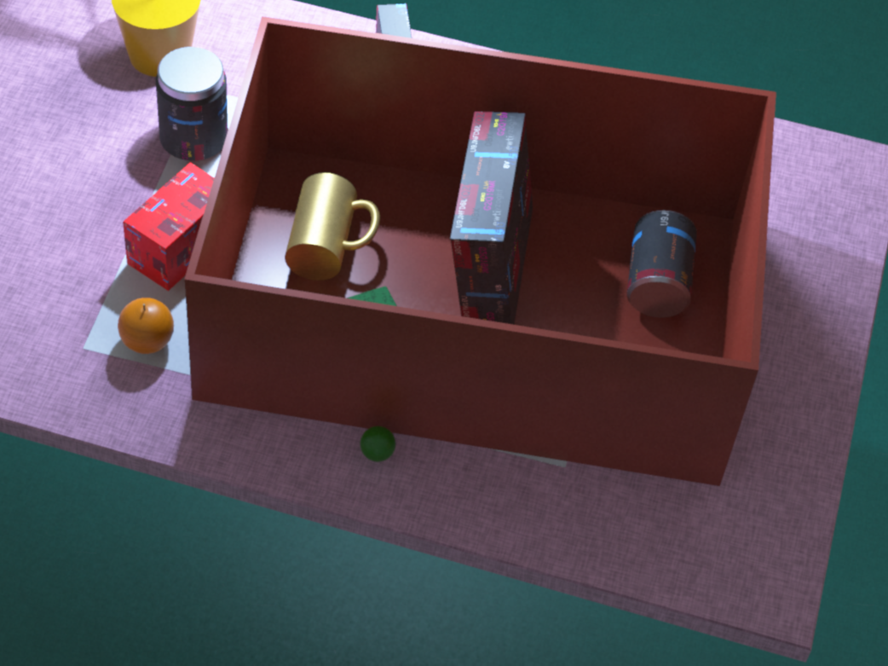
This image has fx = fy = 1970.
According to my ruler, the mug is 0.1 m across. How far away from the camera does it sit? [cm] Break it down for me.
Physical size ~ 10.0 cm (given)
Opposite edges: (294, 219), (371, 239)
Size in pixels = sqrt((371 - 294)**2 + (239 - 219)**2) = 80 px
Distance = focal length * physical size / size in pixels = 1970 * 10.0 / 80 = 246.2 cm
